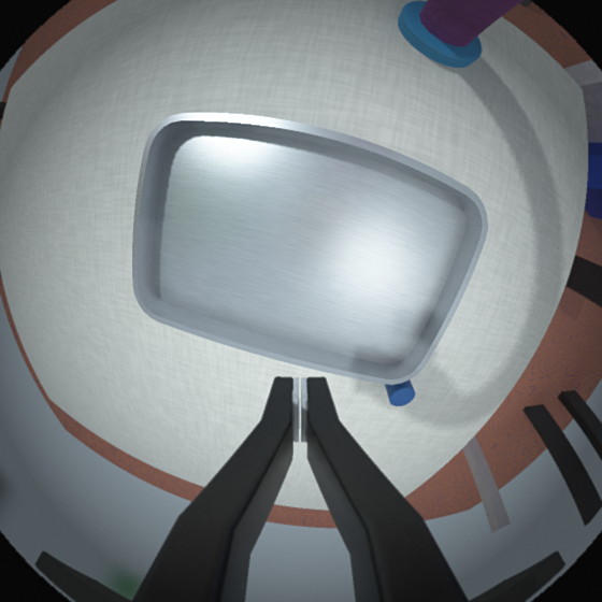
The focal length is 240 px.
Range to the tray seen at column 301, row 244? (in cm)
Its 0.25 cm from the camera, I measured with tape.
I think there's been a mix-up: it looks like 20.1 cm, not 0.25 cm.
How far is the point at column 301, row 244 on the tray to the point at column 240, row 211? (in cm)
6.2 cm or so.
